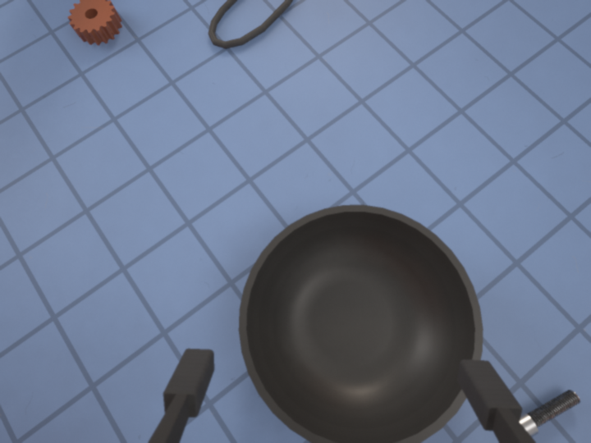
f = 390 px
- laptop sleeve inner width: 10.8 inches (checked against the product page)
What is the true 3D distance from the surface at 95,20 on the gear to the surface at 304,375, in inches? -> around 8.7 inches
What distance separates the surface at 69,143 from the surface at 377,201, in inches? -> around 6.5 inches
